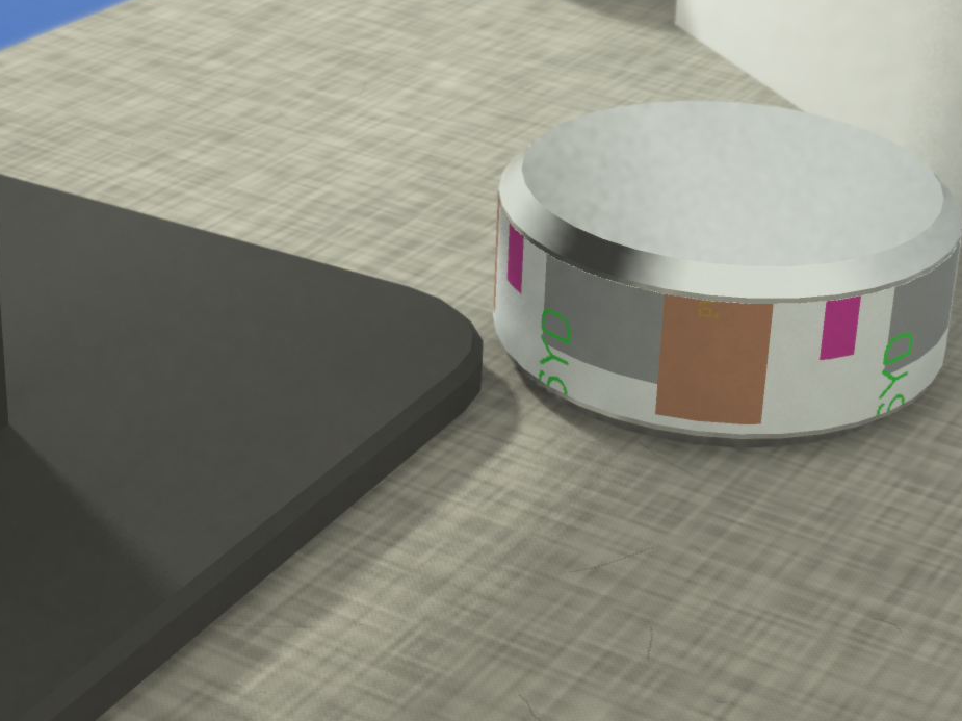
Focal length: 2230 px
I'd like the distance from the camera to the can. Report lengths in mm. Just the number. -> 374
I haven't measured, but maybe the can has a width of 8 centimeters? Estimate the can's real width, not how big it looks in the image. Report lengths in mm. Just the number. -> 82
